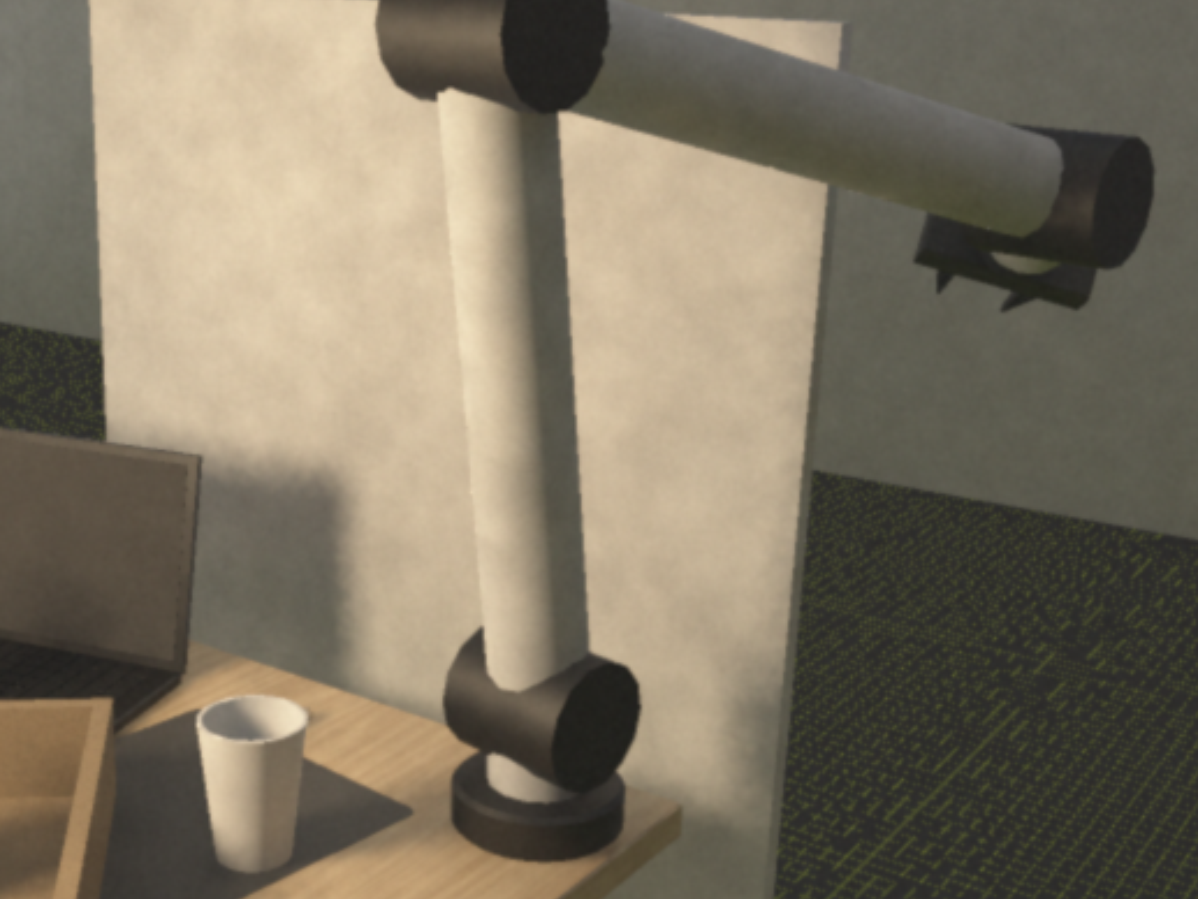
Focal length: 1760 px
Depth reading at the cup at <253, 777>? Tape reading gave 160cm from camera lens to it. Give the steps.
Distance from the camera = 160.0 cm (as stated)
So the depth is 160.0 cm.
